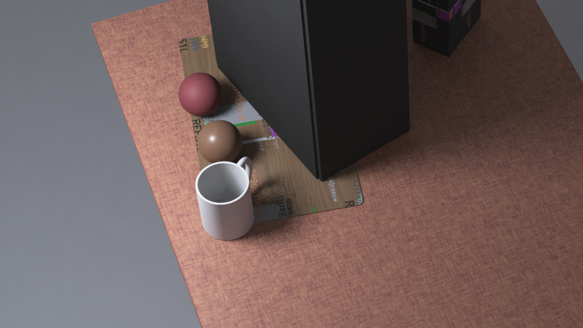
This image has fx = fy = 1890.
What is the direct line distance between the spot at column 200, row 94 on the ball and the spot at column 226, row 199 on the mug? about 0.17 m
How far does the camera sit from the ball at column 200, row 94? about 2.85 m
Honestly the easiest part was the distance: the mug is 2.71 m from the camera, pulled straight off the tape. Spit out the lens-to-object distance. 2.71 m
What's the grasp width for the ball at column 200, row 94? about 0.06 m
